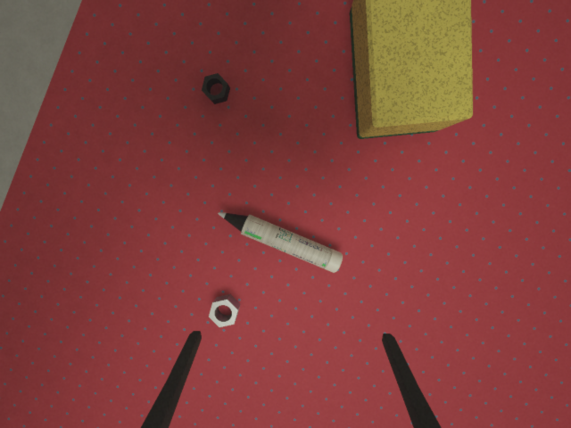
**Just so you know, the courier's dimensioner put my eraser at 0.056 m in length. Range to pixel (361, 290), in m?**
0.195

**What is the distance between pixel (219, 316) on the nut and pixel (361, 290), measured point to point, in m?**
0.109

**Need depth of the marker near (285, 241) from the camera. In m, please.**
0.177

